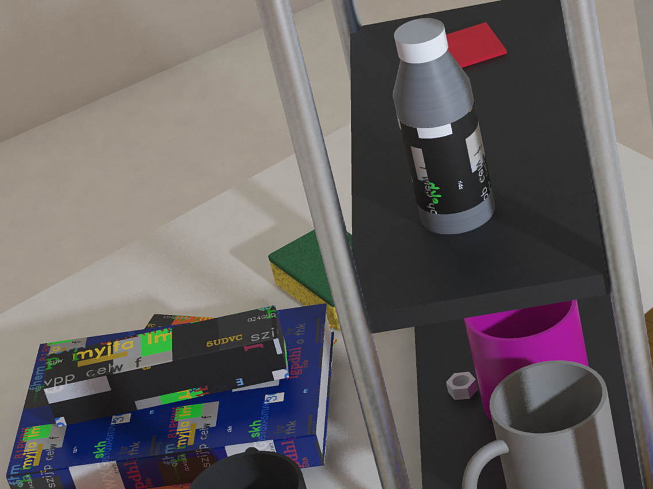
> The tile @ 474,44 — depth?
Around 4.9 ft
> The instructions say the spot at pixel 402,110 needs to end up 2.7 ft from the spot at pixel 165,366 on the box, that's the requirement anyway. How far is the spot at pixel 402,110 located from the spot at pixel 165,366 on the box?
Around 1.3 ft
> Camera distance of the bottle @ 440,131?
Around 4.2 ft
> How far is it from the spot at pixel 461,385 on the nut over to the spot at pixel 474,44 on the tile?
Around 0.9 ft
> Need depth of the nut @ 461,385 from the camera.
Around 5.2 ft
